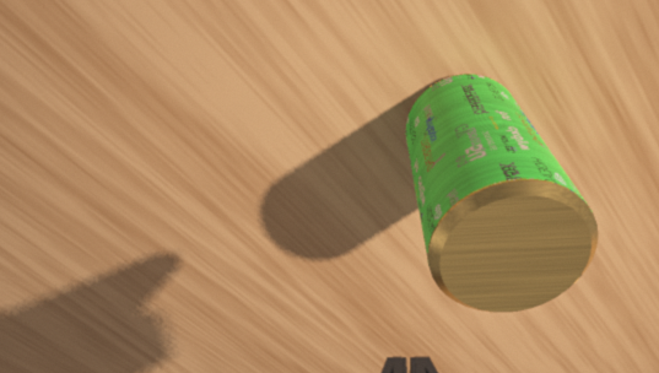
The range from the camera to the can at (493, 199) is 171 mm.
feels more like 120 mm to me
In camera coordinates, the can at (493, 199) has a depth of 171 mm.
